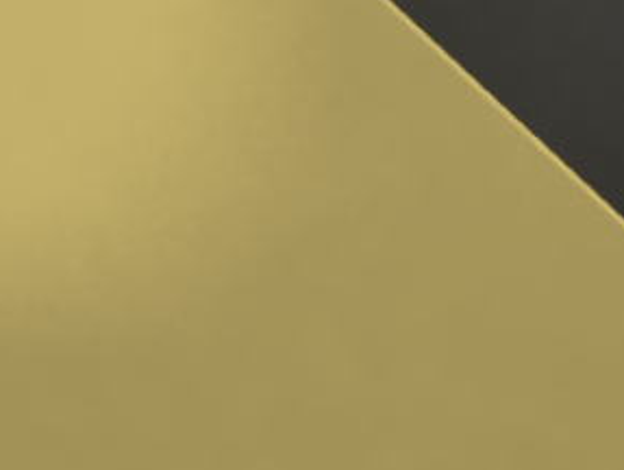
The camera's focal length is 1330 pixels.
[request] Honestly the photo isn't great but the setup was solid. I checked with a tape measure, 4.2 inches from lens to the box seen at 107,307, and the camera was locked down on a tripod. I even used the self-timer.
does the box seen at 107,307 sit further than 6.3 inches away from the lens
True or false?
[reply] false
